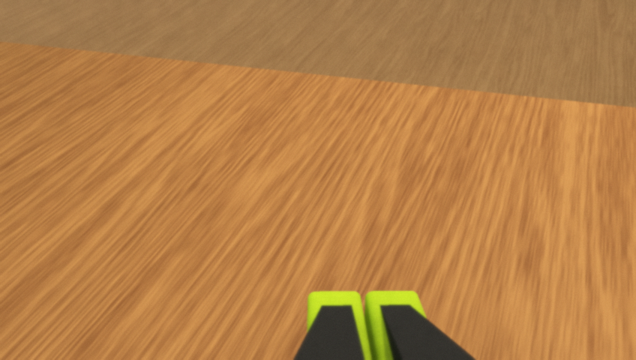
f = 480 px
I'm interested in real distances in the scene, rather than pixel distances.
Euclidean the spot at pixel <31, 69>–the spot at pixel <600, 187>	54 centimeters.
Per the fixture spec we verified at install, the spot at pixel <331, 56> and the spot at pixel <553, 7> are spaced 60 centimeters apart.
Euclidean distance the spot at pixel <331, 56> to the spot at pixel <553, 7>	60 centimeters.
